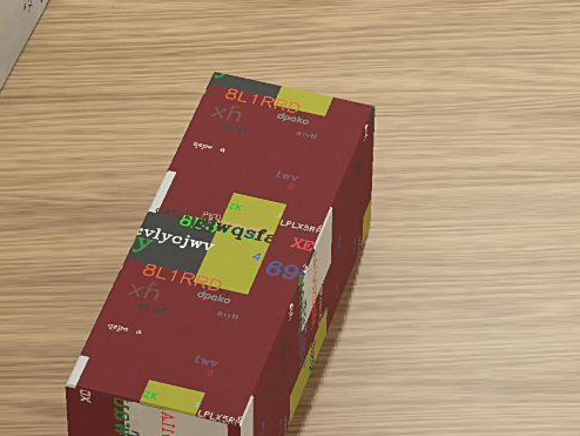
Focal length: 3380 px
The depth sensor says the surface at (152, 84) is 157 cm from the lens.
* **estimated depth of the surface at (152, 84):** 157 cm
